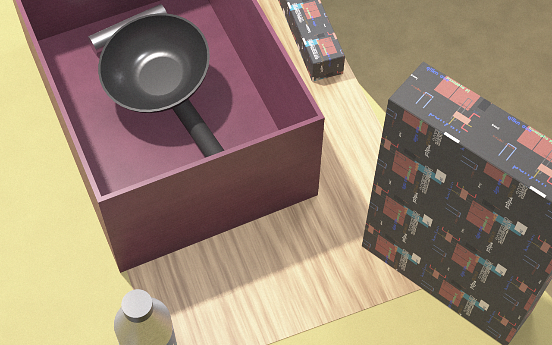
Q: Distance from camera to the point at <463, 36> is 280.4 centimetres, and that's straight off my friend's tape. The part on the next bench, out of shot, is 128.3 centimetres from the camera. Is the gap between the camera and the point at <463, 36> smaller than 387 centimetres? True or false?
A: true
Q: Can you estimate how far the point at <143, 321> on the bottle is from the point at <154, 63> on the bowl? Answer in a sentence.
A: The point at <154, 63> on the bowl and the point at <143, 321> on the bottle are 48.5 centimetres apart.
